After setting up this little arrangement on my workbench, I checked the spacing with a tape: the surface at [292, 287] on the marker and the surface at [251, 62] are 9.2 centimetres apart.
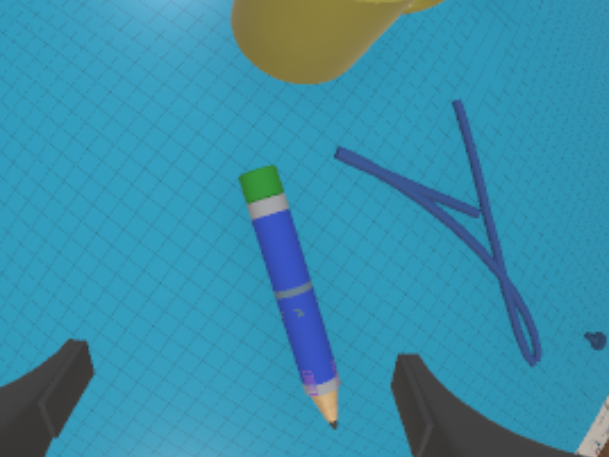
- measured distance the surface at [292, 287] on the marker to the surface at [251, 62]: 9.2 centimetres.
